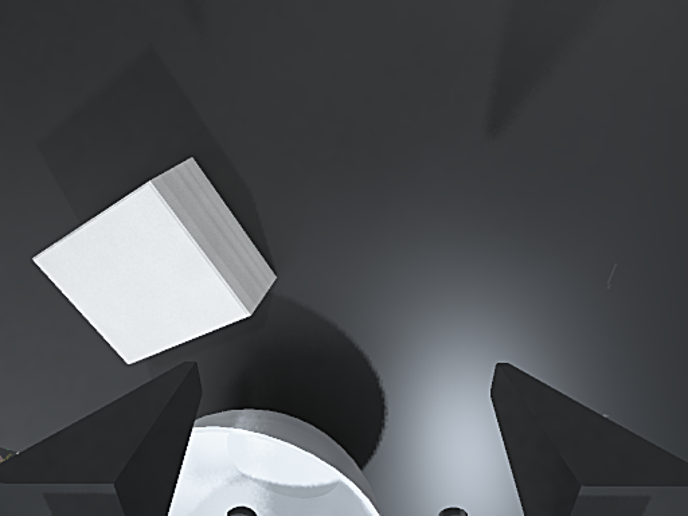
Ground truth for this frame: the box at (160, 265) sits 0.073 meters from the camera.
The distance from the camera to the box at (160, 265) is 0.073 meters.
